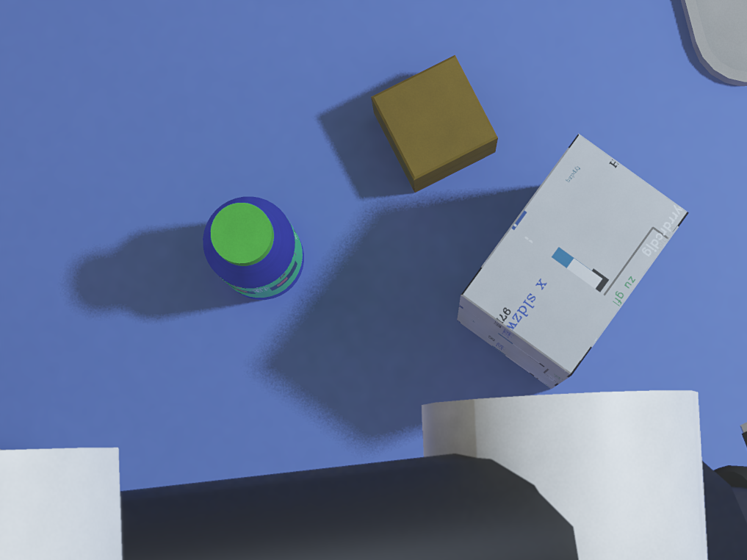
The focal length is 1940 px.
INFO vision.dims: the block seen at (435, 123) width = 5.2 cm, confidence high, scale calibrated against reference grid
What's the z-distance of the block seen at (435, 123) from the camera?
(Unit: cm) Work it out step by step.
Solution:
True size = 5.2 cm, as given
Edges: (390, 146), (478, 101)
Size in pixels = sqrt((478 - 390)^2 + (146 - 101)^2) = 99 px
Depth = focal length * true size / size in pixels = 1940 * 5.2 / 99 = 101.9 cm
